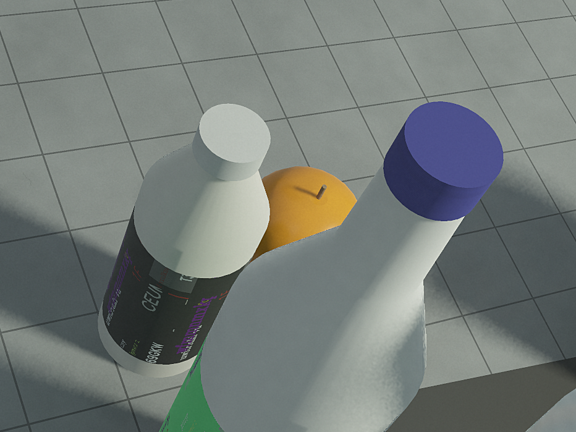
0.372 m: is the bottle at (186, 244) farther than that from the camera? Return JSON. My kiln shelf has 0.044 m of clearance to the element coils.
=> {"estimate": true}
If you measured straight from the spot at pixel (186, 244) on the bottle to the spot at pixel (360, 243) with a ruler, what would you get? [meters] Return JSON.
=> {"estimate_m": 0.16}
